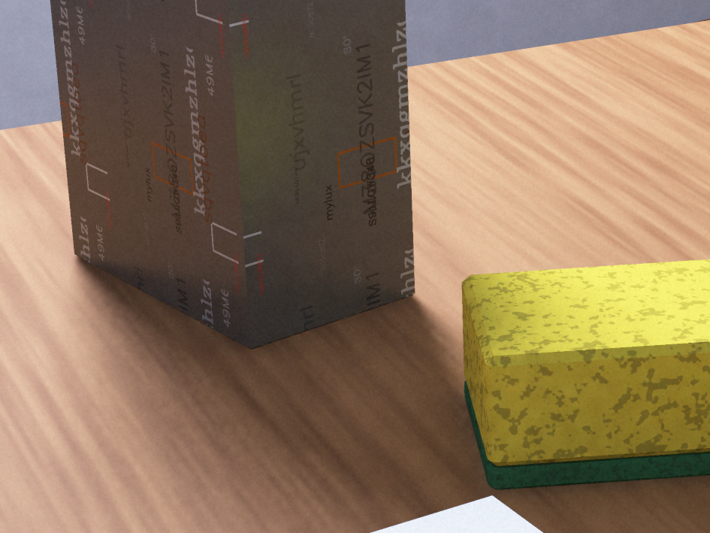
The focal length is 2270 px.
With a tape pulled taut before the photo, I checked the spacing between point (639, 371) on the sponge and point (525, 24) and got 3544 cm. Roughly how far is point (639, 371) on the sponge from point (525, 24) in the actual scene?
3544 cm can't be right. It looks like about 3544 millimetres.
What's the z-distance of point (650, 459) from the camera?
I'd say 552 millimetres.
